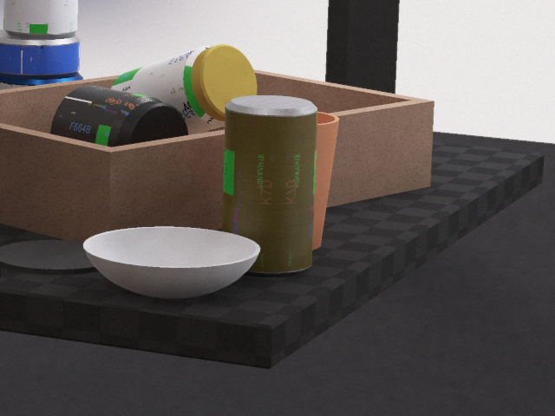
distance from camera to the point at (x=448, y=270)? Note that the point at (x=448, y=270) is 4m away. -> 4m
